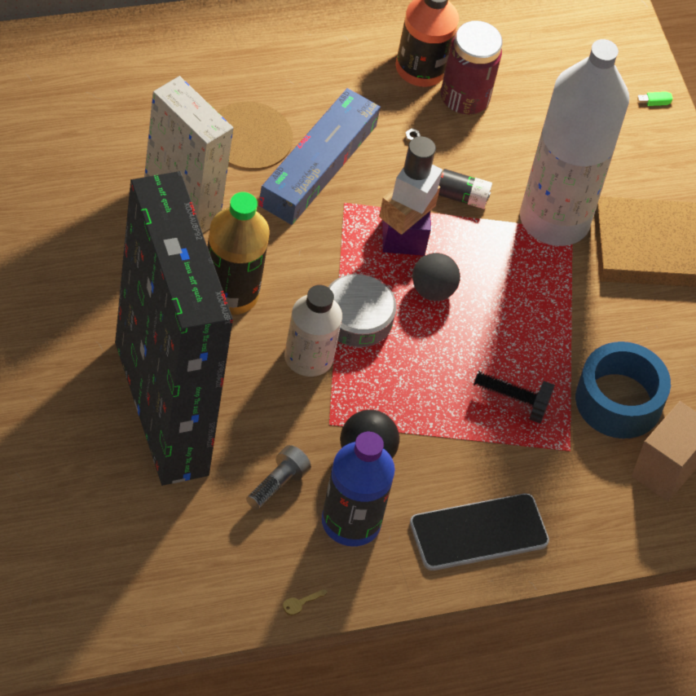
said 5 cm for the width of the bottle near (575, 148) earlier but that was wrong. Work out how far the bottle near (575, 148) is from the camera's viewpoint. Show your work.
Physical size ≈ 8.7 cm
Endpoints: (541, 131), (613, 152)
Size in pixels = √((613 - 541)² + (152 - 131)²) = 75 px
Focal length ≈ 2870 px
Distance = focal length × physical size / size in pixels = 2870 × 8.7 / 75 = 332.9 cm
